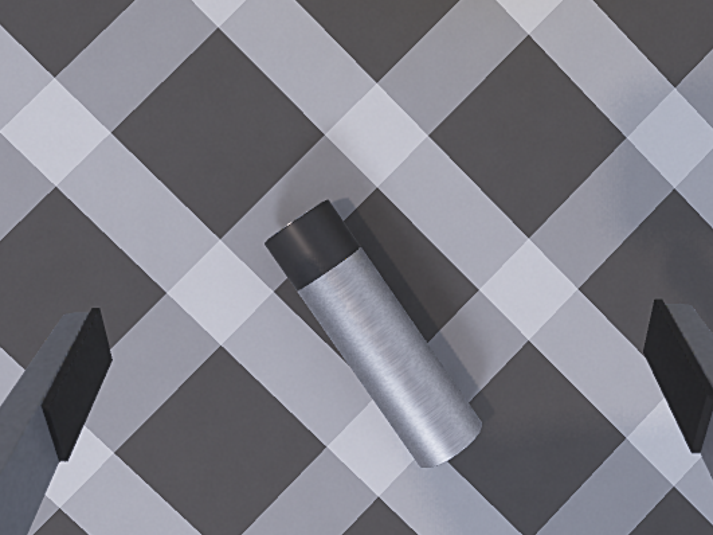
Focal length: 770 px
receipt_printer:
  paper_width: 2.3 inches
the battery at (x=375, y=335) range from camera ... 6.9 inches.
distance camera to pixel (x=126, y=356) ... 7.4 inches.
